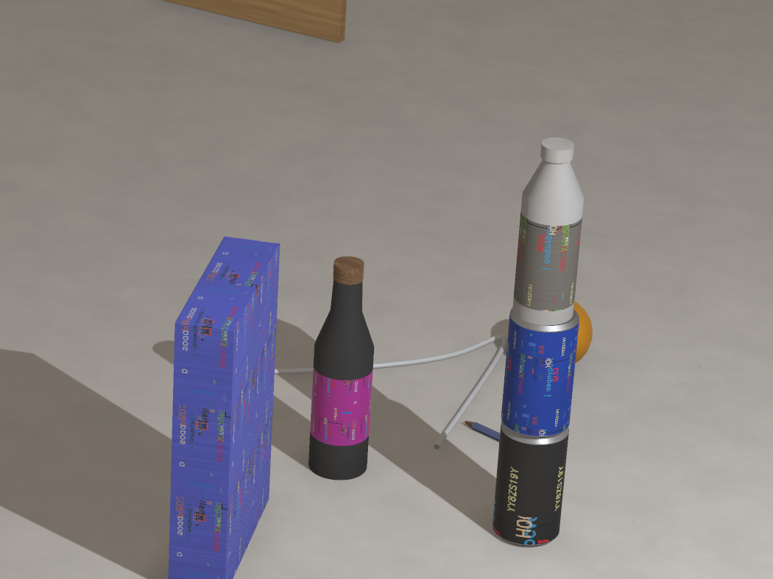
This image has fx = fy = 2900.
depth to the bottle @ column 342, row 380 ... 2.89 m
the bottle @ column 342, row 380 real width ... 0.06 m
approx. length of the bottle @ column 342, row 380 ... 0.24 m
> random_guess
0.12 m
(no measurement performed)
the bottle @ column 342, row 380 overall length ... 0.24 m
